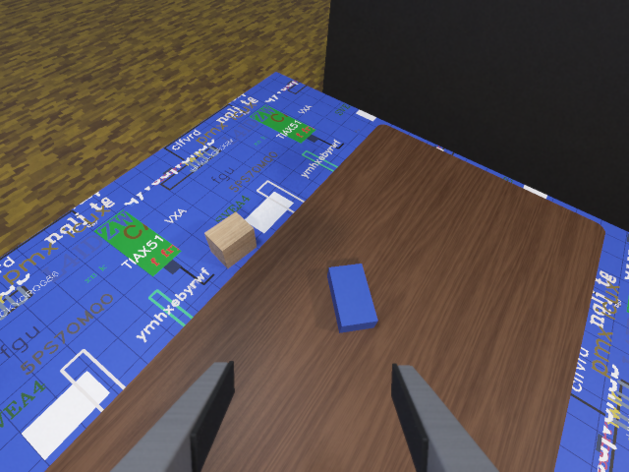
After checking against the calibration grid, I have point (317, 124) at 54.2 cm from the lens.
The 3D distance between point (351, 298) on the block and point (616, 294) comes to 32.7 cm.
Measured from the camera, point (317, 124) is 54.2 cm away.
